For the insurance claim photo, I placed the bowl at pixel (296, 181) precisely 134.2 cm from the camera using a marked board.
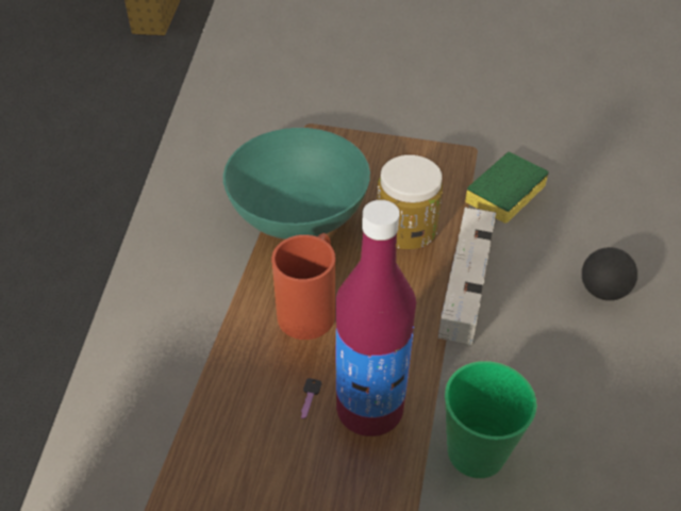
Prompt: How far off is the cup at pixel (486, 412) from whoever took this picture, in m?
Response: 1.002

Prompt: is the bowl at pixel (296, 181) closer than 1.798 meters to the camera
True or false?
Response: true

